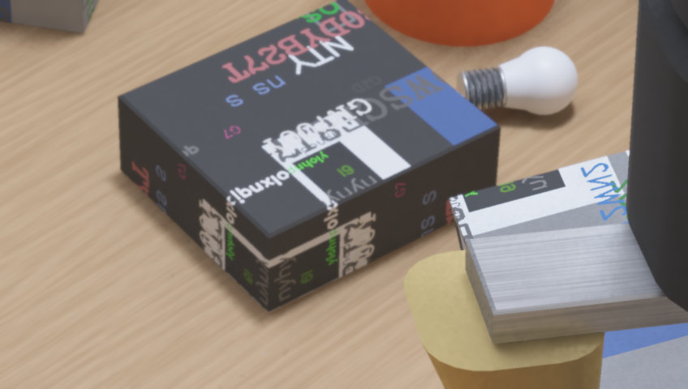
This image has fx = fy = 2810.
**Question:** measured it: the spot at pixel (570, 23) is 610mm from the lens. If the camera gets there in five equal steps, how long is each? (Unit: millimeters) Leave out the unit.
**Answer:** 122

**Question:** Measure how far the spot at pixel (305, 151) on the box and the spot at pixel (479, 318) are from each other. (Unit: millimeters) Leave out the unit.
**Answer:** 260

